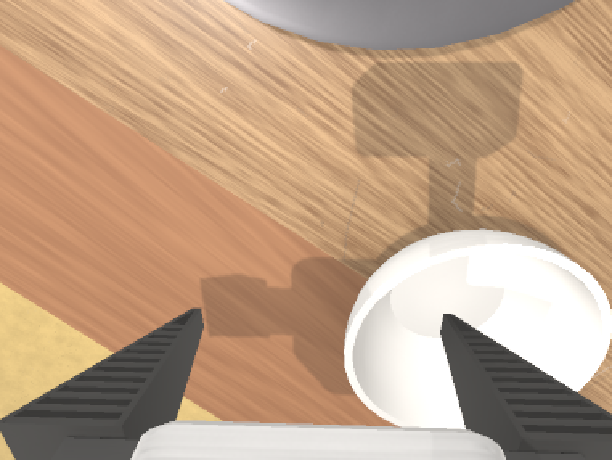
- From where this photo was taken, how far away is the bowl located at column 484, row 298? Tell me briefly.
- Somewhere near 6.2 inches.
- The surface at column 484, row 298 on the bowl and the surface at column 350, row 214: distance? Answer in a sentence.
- The distance is about 2.7 inches.
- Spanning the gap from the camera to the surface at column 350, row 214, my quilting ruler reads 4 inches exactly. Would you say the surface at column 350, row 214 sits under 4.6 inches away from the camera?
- Yes
